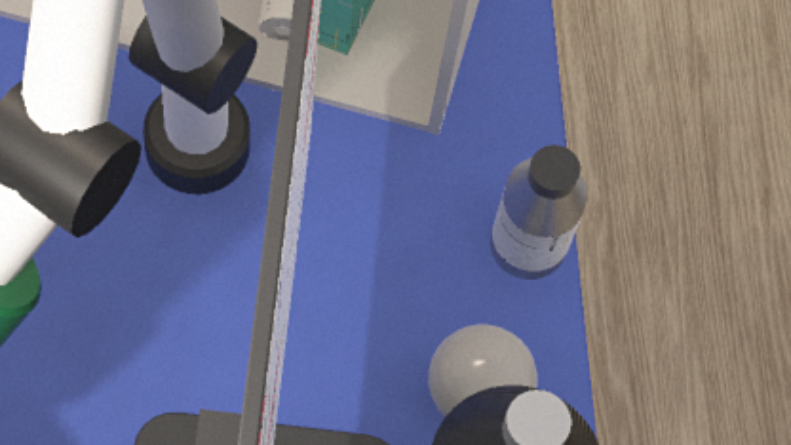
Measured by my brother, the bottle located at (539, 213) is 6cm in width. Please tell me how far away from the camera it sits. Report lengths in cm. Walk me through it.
Physical size: about 6.0 cm (given)
Endpoints: (503, 199), (577, 224)
Size in pixels = sqrt((577 - 503)^2 + (224 - 199)^2) = 78 px
Focal length: about 1980 px
Depth = focal length * physical size / size in pixels = 1980 * 6.0 / 78 = 152.3 cm
